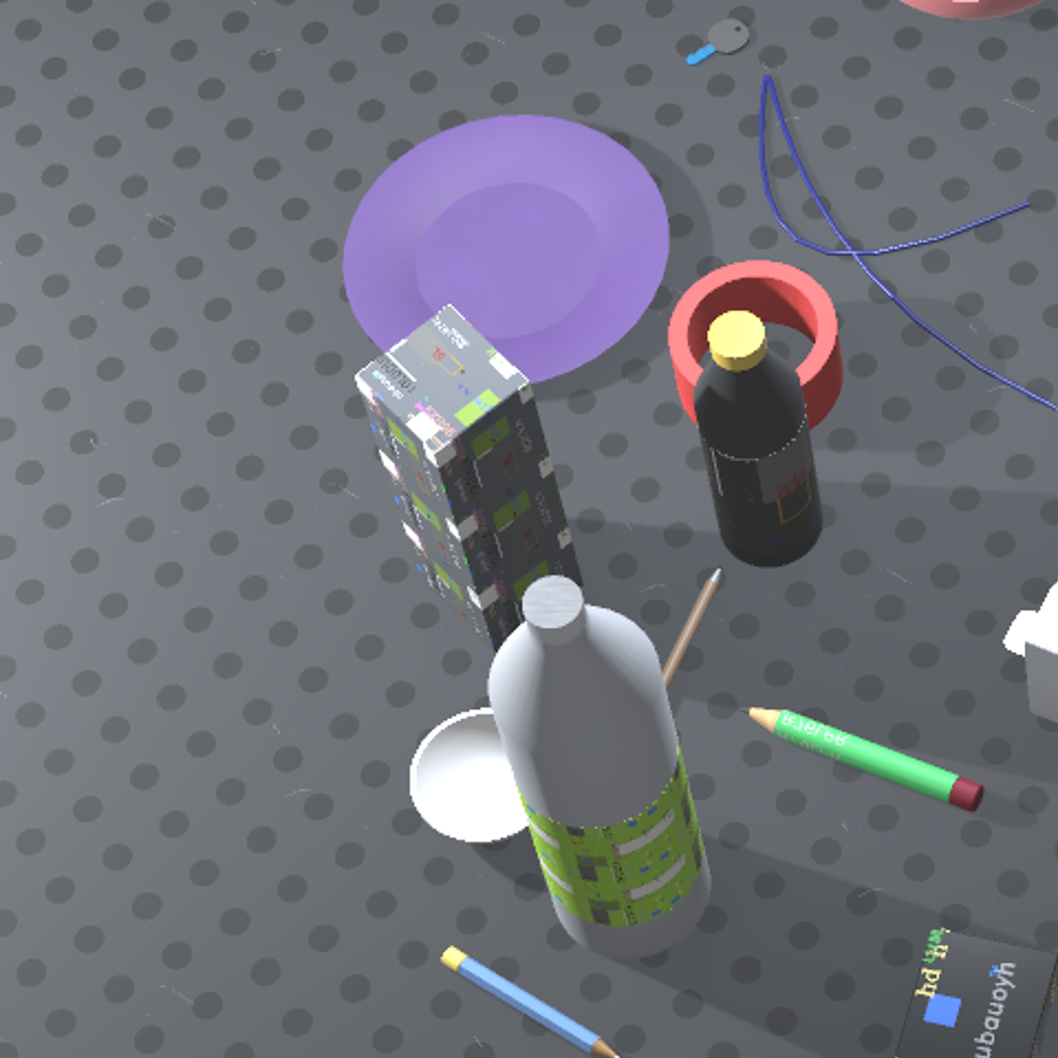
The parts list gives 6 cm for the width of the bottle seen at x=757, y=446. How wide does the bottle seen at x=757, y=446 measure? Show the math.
Physical span = 6.0 cm (from the question)
So the width is 6.0 cm.
